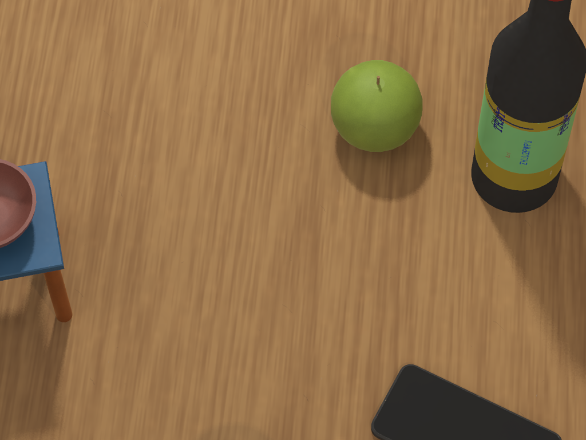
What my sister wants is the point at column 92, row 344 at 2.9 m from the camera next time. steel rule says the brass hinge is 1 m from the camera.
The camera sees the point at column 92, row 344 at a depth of 1.5 m.
